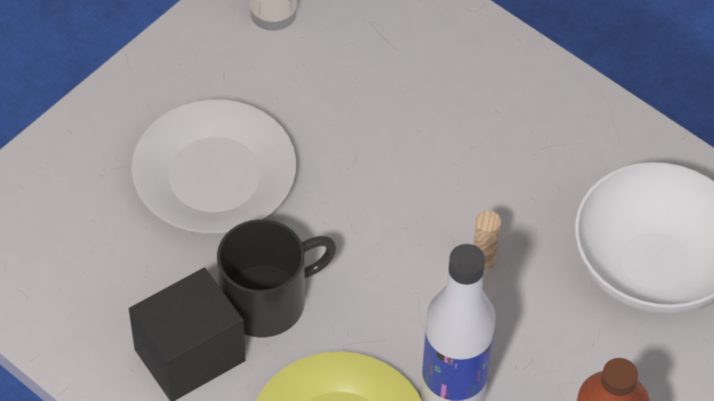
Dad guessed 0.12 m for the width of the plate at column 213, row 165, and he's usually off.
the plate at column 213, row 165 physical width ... 0.16 m
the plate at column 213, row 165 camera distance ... 2.08 m
